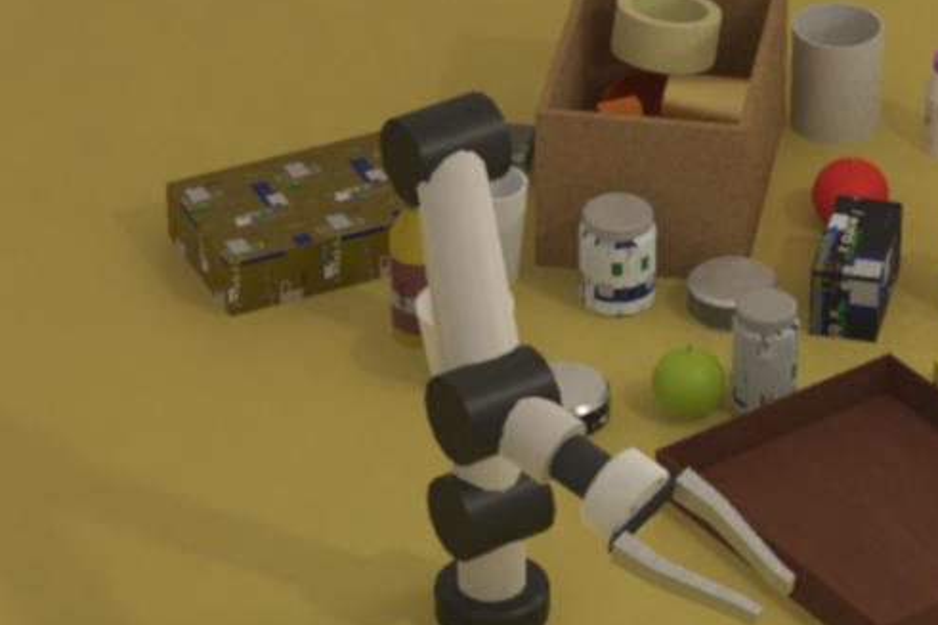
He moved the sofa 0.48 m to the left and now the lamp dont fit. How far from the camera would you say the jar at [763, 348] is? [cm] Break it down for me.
True size ≈ 5.8 cm
Edges: (731, 350), (796, 351)
Apparent size = √((796 − 731)² + (351 − 350)²) = 65 px
Focal length ≈ 4840 px
Distance = focal length × true size ÷ apparent size = 4840 × 5.8 ÷ 65 = 431.9 cm
